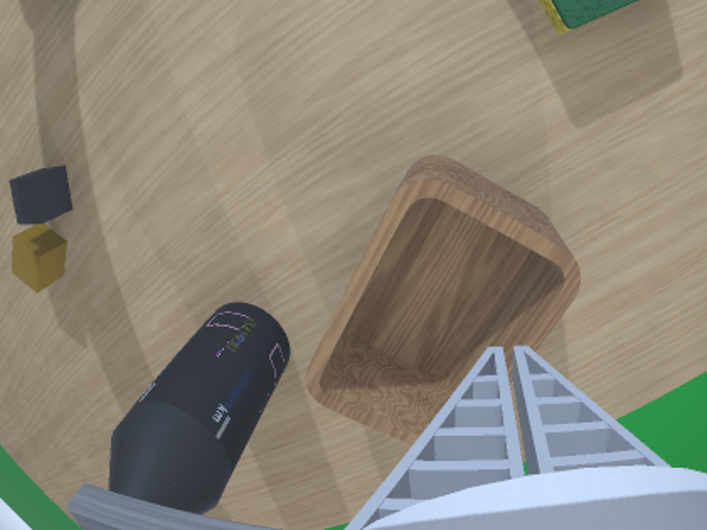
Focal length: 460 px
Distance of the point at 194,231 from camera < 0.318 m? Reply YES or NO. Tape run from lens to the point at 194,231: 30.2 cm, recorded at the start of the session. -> YES
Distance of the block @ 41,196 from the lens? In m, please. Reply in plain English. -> Depth: 0.284 m.
